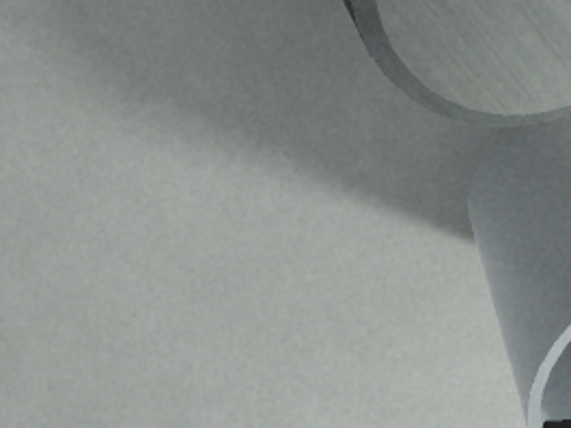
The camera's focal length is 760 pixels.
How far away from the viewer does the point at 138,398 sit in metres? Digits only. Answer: 0.335
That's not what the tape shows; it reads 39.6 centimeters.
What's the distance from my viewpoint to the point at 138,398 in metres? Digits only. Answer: 0.396
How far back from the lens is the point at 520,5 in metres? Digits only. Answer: 0.165
